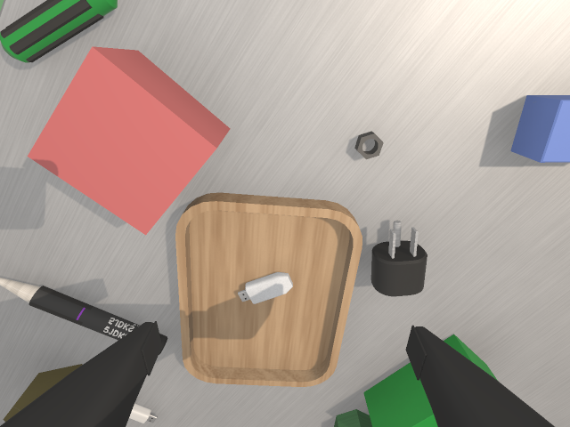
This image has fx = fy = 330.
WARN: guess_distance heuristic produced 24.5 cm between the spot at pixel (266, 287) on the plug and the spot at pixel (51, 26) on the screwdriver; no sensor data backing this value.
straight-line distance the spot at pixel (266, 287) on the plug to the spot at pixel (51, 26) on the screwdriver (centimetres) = 17.4
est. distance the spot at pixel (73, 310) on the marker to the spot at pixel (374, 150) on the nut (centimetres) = 21.6
